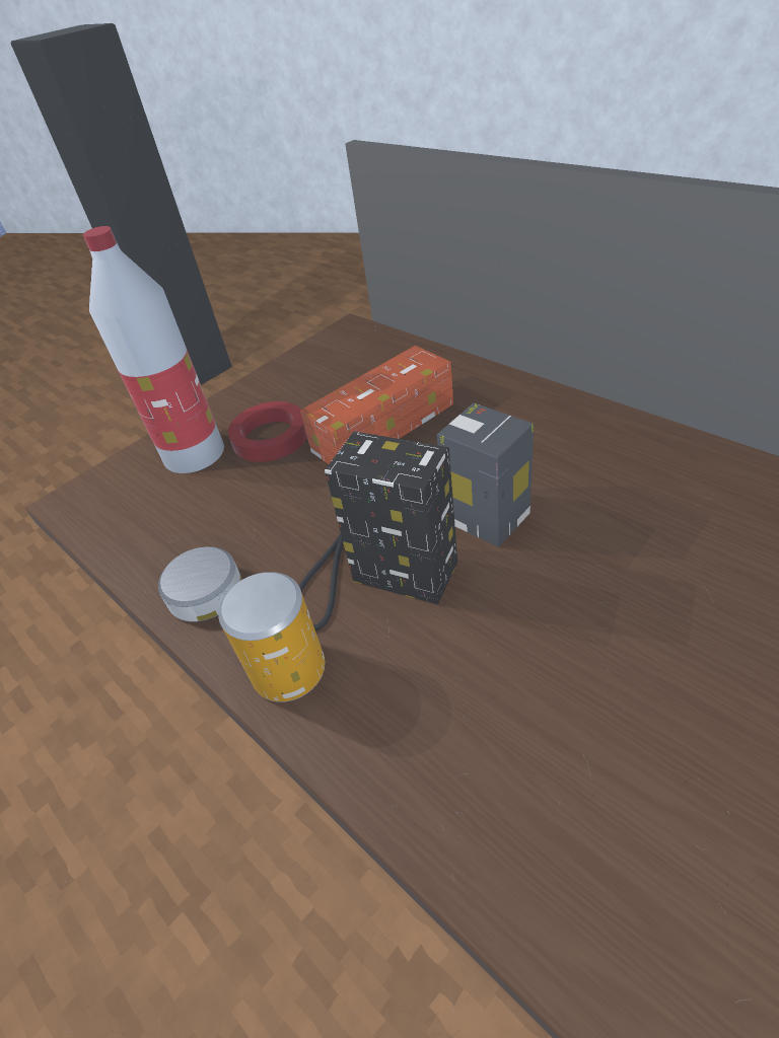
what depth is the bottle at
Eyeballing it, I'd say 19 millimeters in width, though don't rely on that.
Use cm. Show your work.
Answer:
Physical size ≈ 8.6 cm
Opposite edges: (114, 363), (180, 333)
Apparent size = √((180 - 114)² + (363 - 333)²) = 72 px
Focal length ≈ 630 px
Depth = focal length · physical size / apparent size = 630 · 8.6 / 72 = 75.2 cm
